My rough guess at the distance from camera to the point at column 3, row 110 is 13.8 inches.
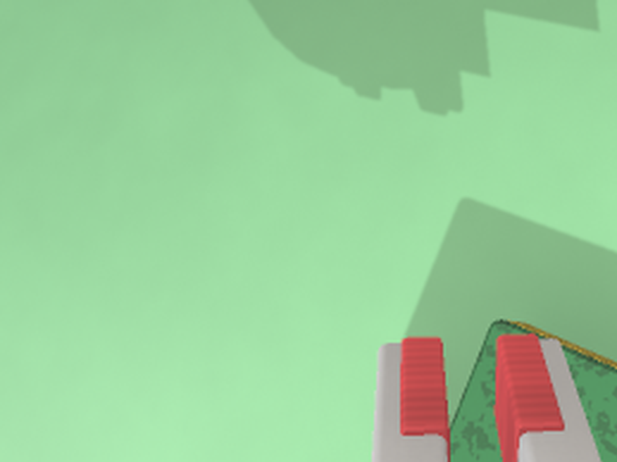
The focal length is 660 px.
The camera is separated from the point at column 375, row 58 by 9.6 inches.
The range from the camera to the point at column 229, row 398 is 9.9 inches.
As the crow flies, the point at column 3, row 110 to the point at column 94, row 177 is 2.8 inches.
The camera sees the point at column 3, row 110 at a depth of 13.2 inches.
